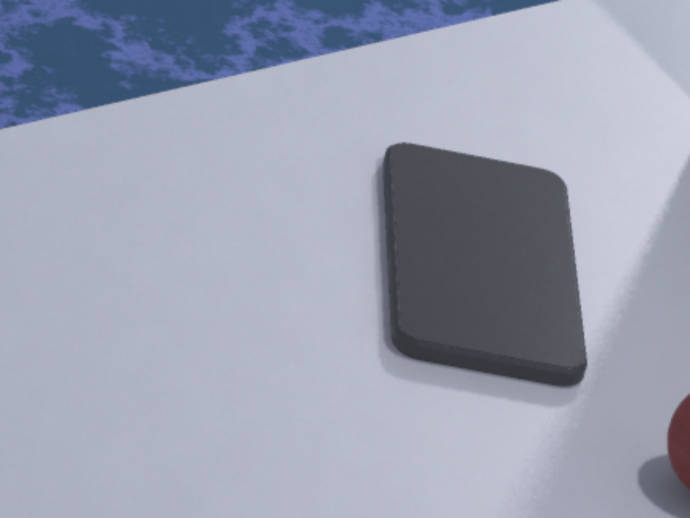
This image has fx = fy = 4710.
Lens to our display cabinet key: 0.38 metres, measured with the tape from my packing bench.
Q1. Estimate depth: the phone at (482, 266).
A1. That's 1.77 metres.

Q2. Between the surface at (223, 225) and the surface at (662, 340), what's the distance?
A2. Just about 0.17 metres.

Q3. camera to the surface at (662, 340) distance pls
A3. I'd estimate 1.77 metres.

